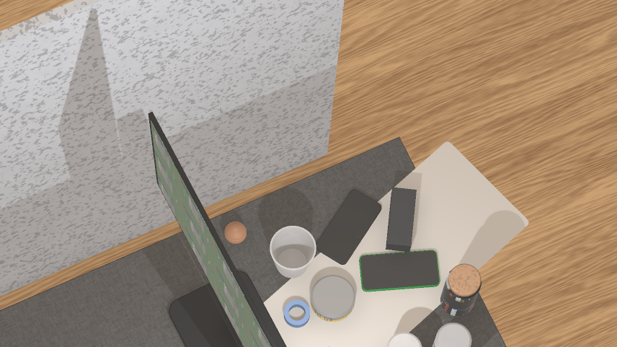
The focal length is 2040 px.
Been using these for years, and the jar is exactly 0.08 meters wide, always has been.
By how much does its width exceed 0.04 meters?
0.04 meters

